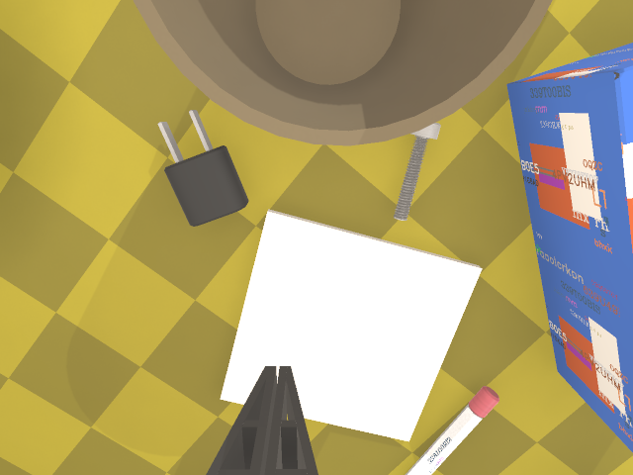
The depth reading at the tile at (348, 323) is 19 cm.
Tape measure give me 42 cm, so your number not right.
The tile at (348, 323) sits 42 cm from the camera.
